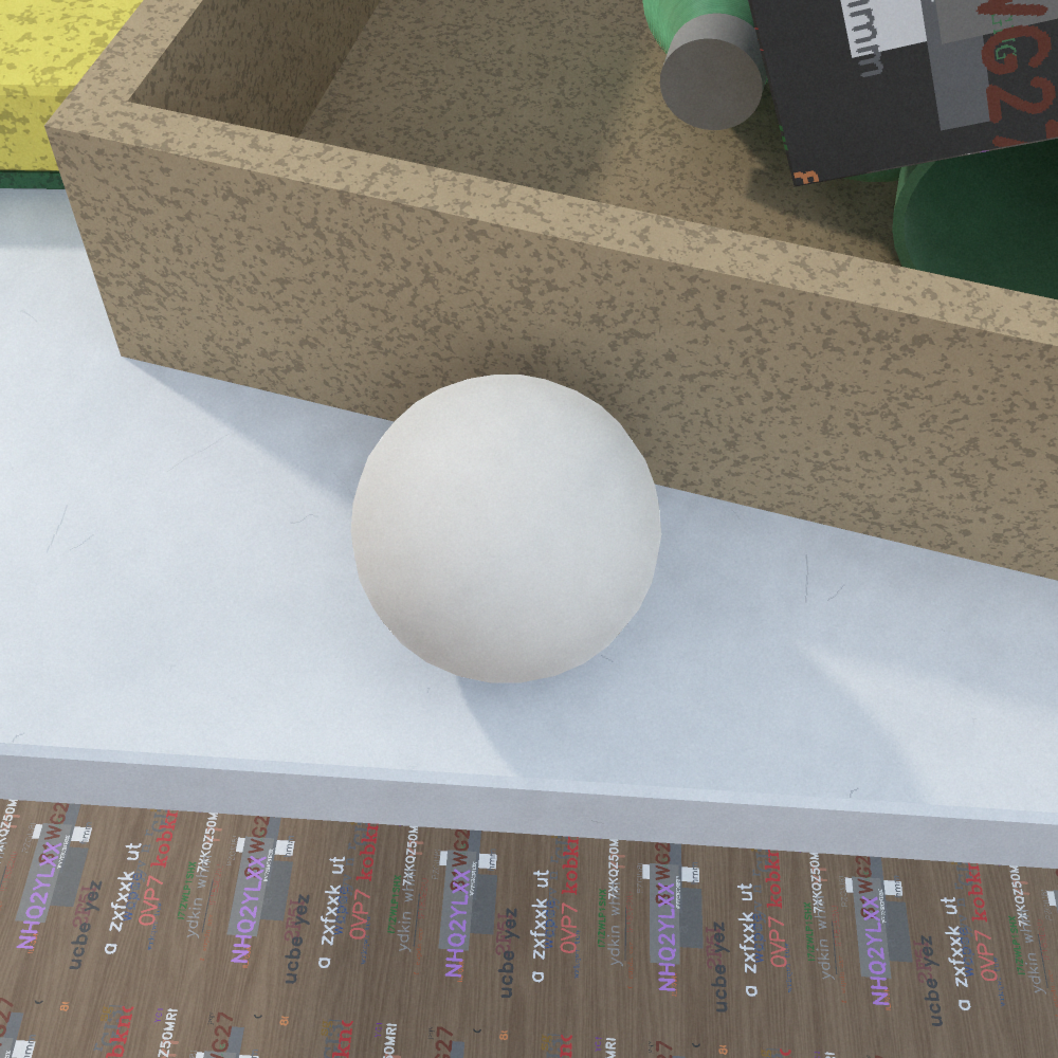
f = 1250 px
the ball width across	6 centimetres
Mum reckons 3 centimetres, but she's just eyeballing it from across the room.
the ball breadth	6 centimetres
